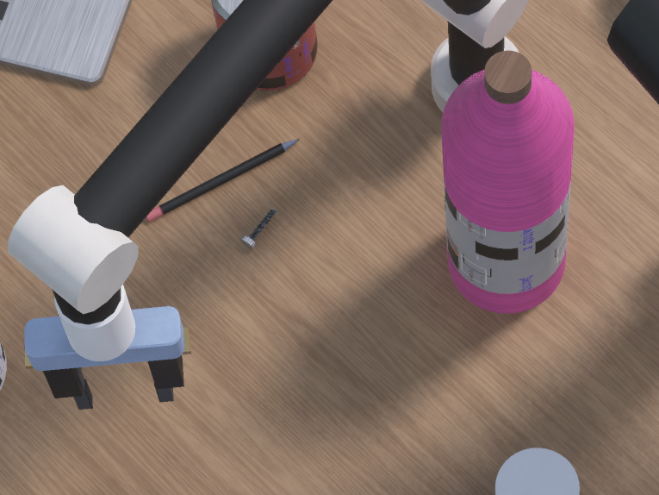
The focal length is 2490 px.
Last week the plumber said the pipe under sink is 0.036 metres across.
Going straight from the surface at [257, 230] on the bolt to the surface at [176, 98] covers 0.4 metres.
